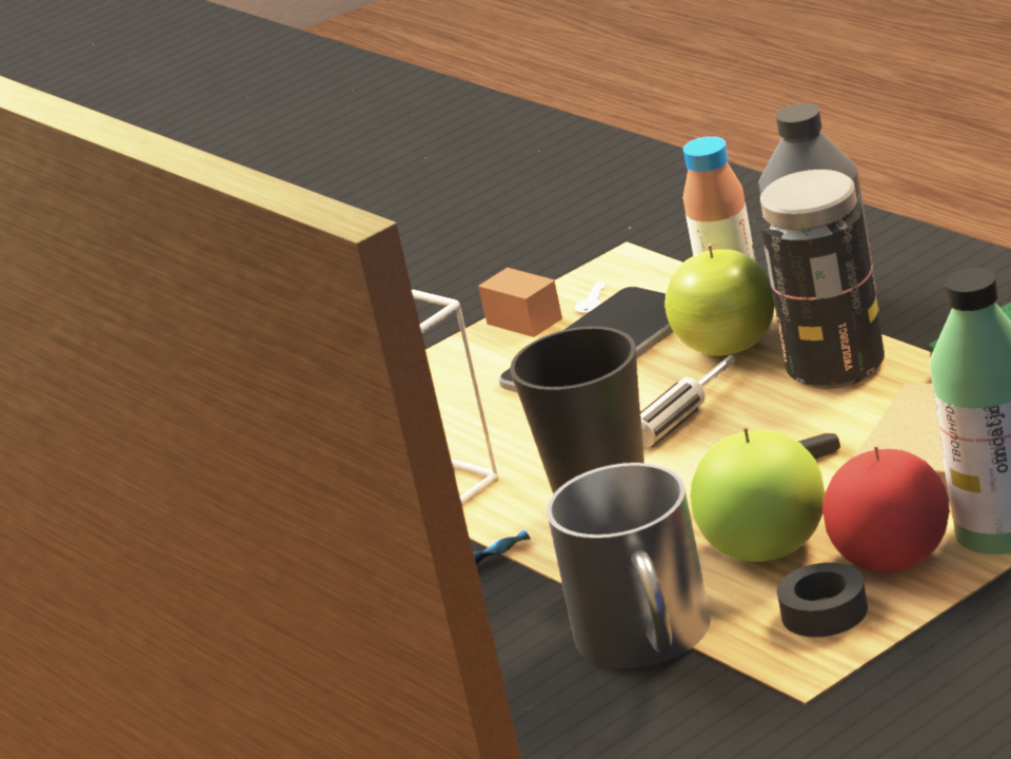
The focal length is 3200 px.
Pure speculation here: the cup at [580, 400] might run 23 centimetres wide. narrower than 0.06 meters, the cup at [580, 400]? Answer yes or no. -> no
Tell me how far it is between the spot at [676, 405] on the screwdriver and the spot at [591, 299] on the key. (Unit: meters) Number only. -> 0.22
